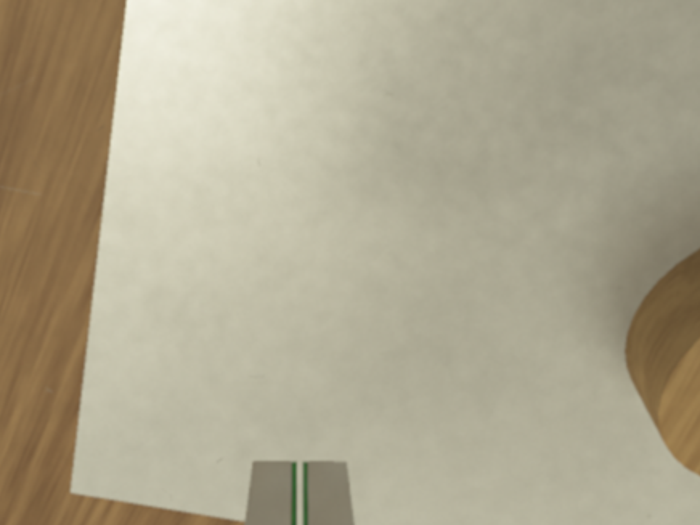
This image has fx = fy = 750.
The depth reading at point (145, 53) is 13.9 cm.
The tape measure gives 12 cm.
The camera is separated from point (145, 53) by 12 cm.
